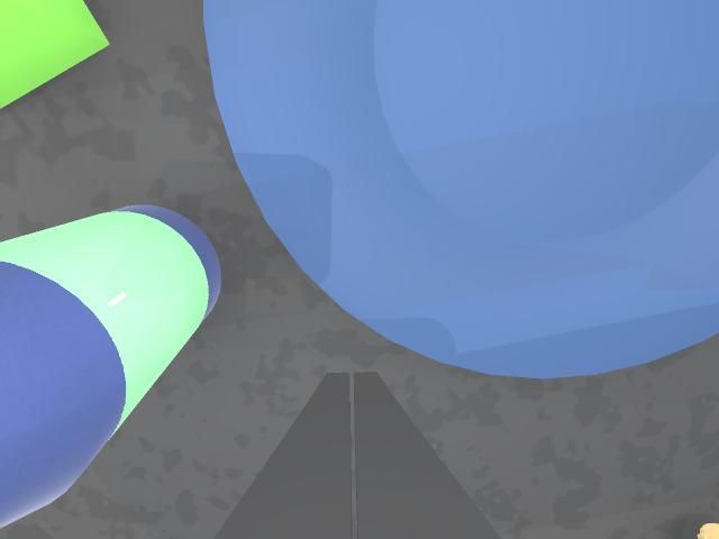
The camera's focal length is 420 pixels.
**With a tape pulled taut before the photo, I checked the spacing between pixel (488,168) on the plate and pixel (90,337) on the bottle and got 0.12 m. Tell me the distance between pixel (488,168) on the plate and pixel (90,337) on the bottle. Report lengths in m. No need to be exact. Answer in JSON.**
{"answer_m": 0.12}

